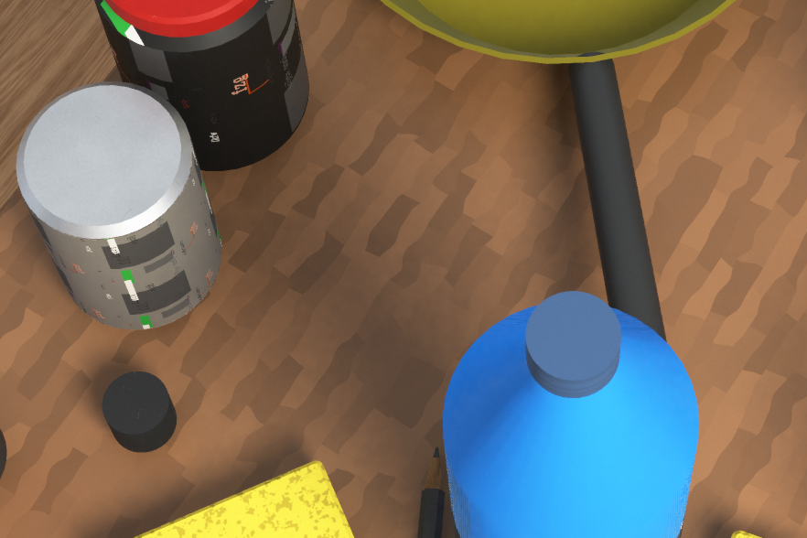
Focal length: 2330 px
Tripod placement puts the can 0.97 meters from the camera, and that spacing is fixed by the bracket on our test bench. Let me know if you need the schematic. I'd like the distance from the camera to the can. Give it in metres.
0.97 meters.
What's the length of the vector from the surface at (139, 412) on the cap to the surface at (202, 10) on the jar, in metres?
Approximately 0.182 meters.
